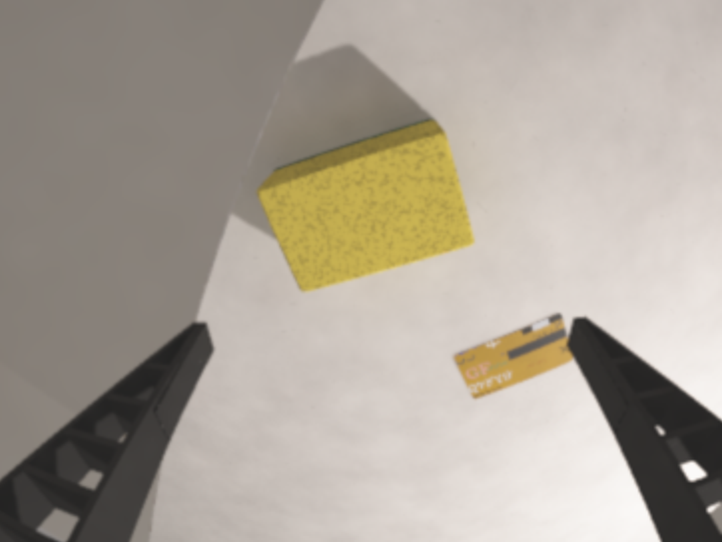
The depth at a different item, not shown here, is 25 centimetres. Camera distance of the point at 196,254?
Approximately 112.8 centimetres.
